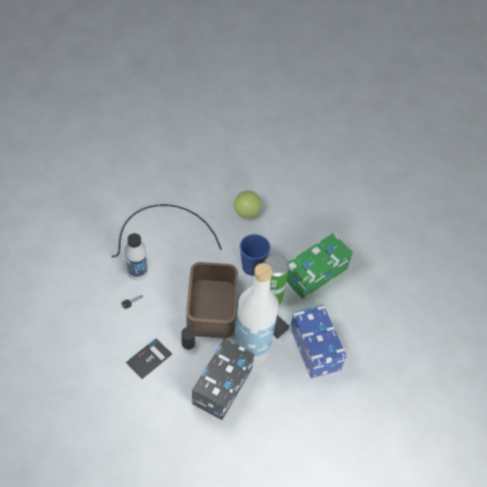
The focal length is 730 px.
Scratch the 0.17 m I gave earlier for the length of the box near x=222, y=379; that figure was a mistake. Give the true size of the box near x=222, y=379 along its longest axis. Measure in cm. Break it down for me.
Depth ≈ 144.7 cm
Edges: (204, 410), (240, 347)
Size in pixels = √((240 - 204)² + (410 - 347)²) = 73 px
Physical size = depth · size in pixels / focal length = 144.7 · 73 / 730 = 14.5 cm
